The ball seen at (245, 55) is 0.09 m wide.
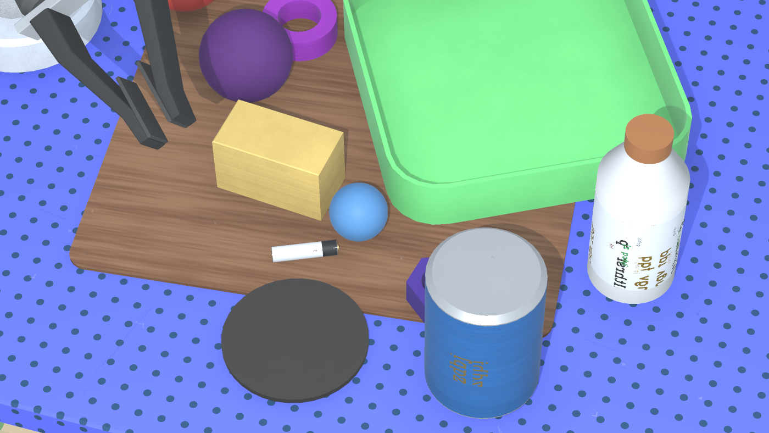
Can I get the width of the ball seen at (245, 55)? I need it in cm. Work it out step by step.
Real size = 9.0 cm (as stated)
No estimate is needed, so the answer is 9.0 cm.
